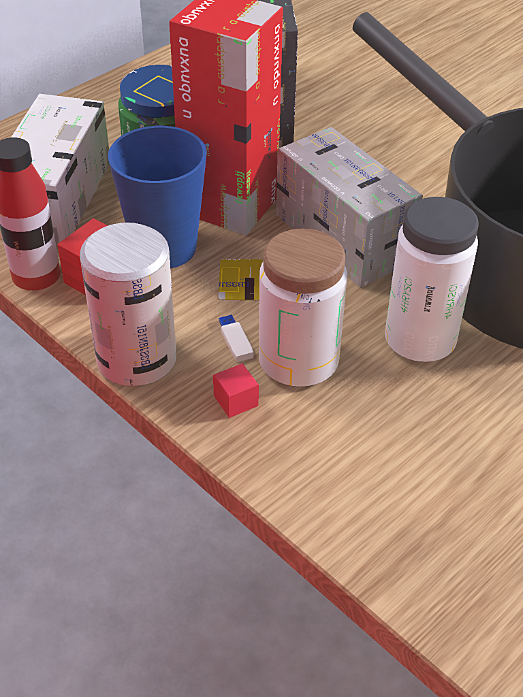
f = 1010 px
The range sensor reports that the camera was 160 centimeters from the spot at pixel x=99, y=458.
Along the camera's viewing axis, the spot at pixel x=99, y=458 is 160 centimeters out.
